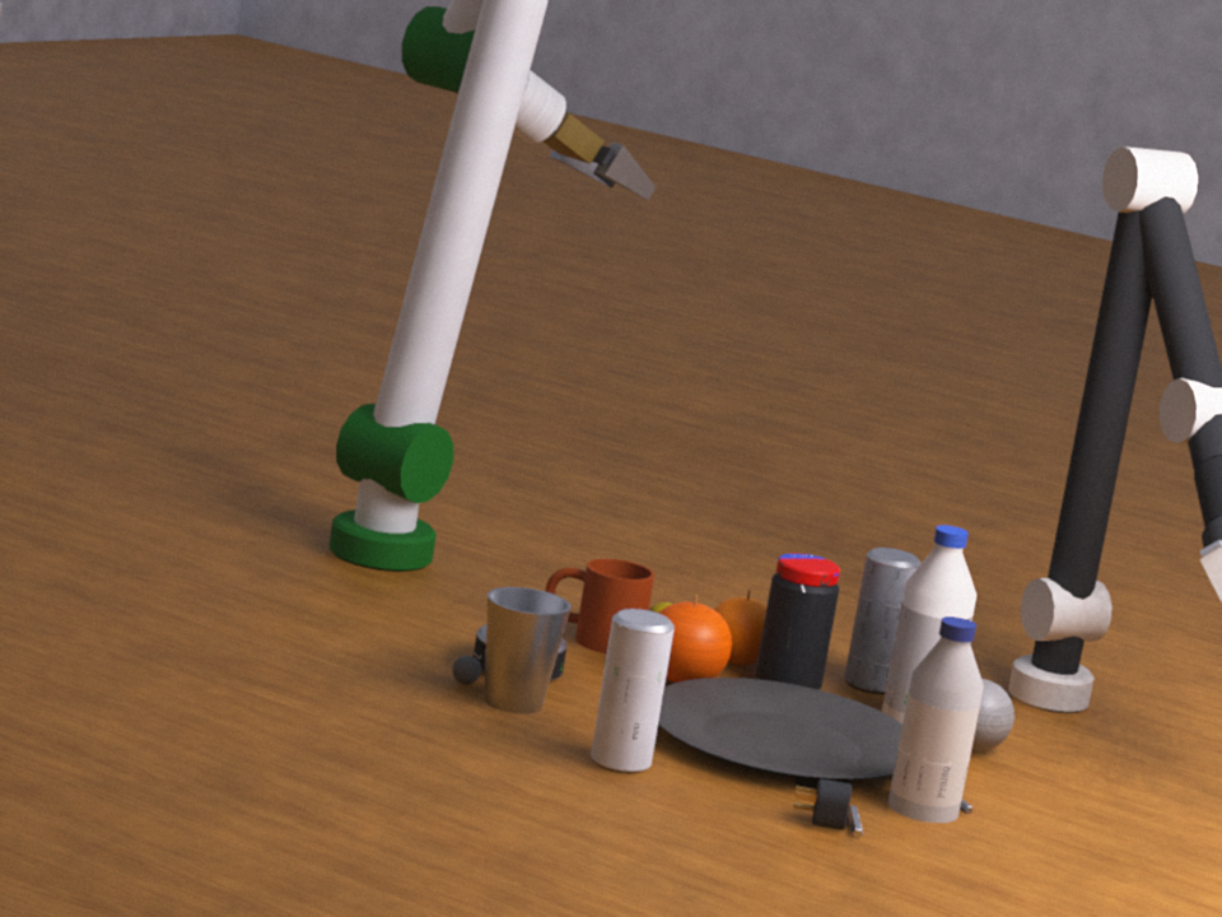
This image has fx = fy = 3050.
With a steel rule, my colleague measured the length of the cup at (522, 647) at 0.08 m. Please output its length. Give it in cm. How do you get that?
Real size = 8.0 cm (as stated)
No estimate is needed, so the answer is 8.0 cm.
